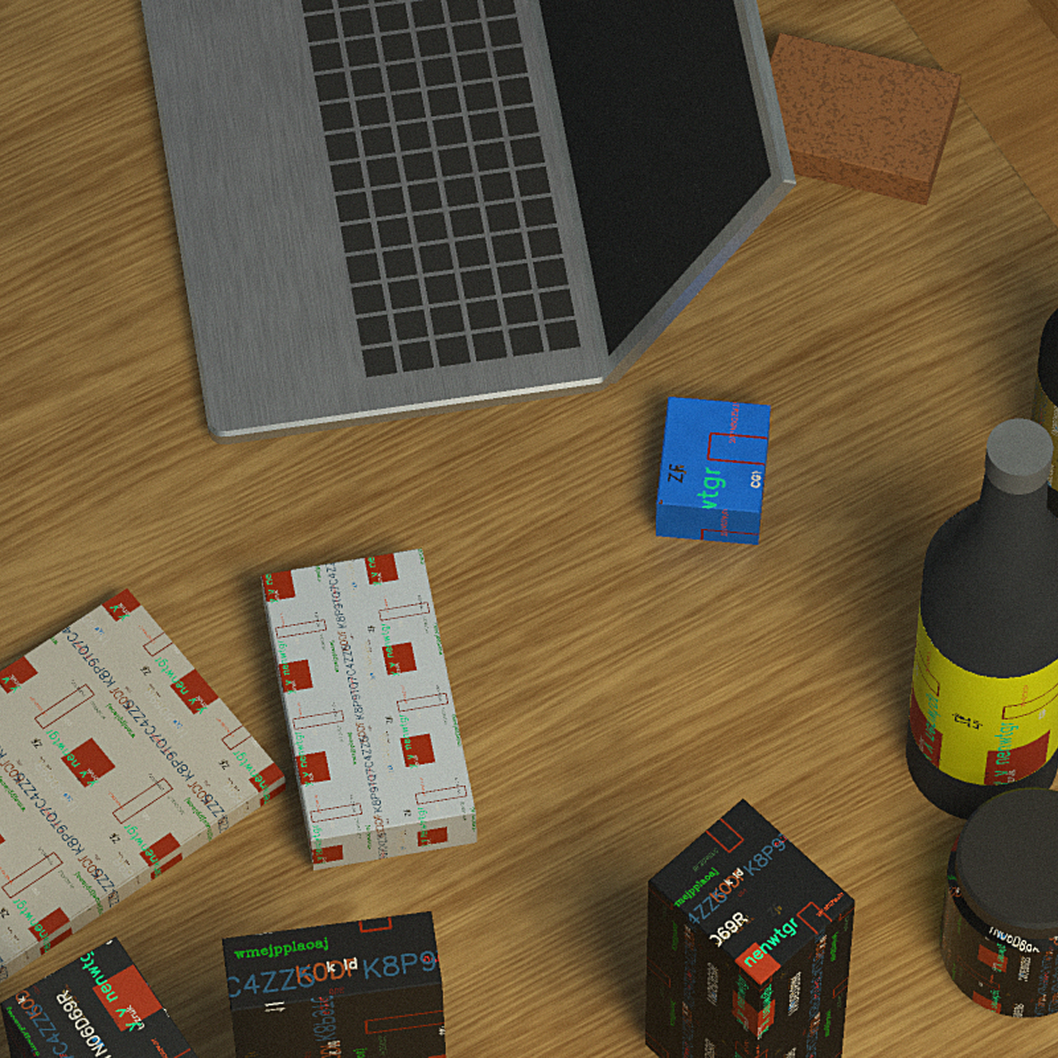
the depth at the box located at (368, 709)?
About 2.97 m
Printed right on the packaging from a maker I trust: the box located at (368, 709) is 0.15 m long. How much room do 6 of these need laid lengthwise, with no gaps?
0.9 m
